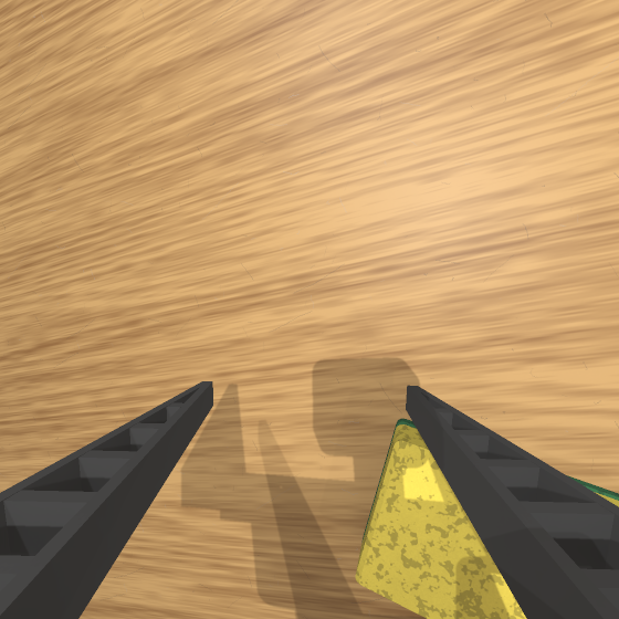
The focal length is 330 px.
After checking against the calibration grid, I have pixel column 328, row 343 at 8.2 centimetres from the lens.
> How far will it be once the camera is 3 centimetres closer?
5.2 centimetres.
